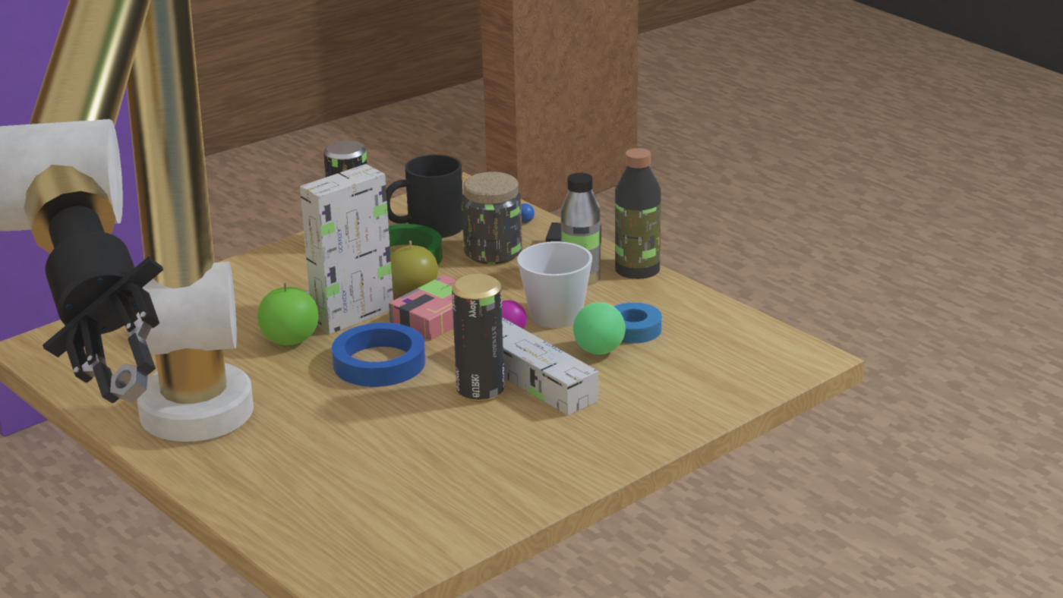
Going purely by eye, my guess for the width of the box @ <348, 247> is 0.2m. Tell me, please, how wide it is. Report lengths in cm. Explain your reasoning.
Distance ≈ 215.0 cm
Edge pixels: (306, 252), (388, 245)
Size in the image = √((388 - 306)² + (252 - 245)²) = 82 px
Focal length ≈ 1850 px
Physical size = distance × size in the image / focal length = 215.0 × 82 / 1850 = 9.5 cm
